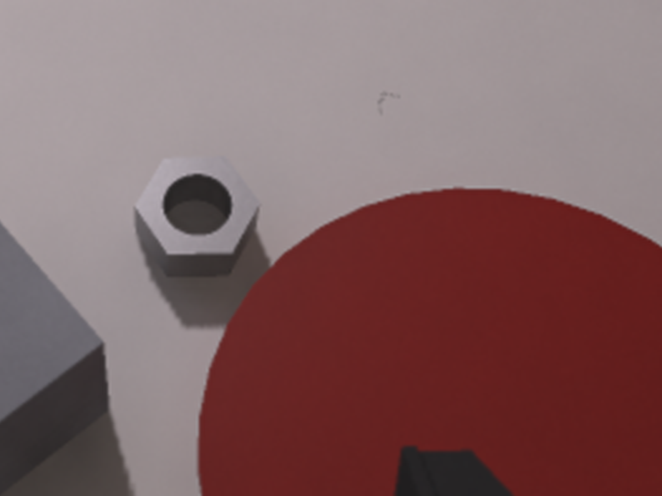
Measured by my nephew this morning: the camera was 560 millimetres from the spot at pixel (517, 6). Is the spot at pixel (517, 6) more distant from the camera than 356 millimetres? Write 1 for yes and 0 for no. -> 1
